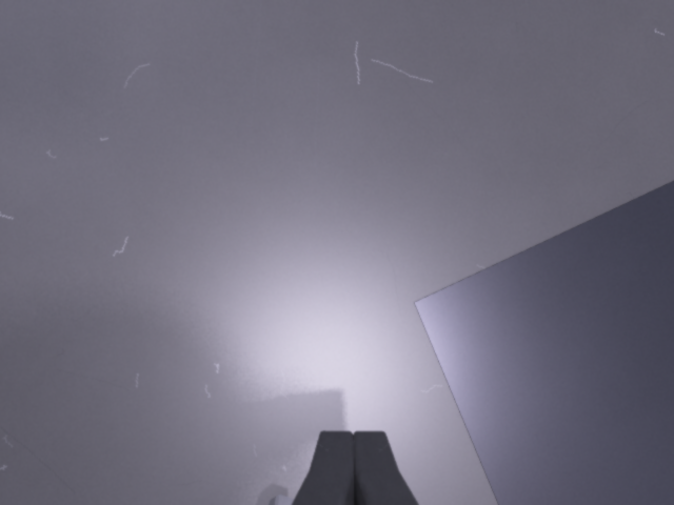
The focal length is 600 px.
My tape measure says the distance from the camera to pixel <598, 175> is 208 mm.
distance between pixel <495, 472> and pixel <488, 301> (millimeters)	57
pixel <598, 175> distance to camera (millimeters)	208
